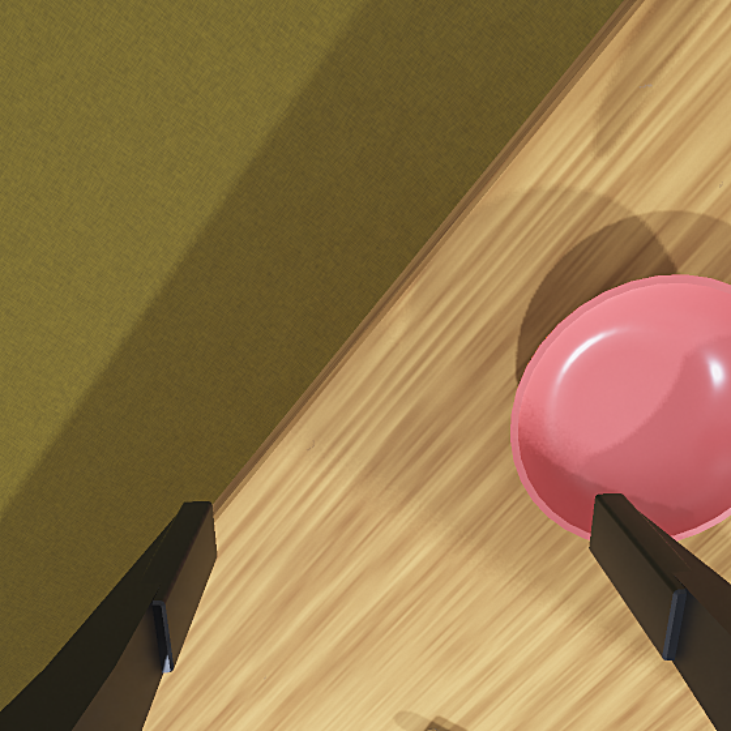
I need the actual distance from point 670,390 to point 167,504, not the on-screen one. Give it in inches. 40.4 inches.
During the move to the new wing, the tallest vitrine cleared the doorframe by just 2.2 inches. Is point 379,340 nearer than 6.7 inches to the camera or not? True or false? False.
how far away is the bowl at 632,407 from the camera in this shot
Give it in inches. 9.3 inches.
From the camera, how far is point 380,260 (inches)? 37.9 inches.
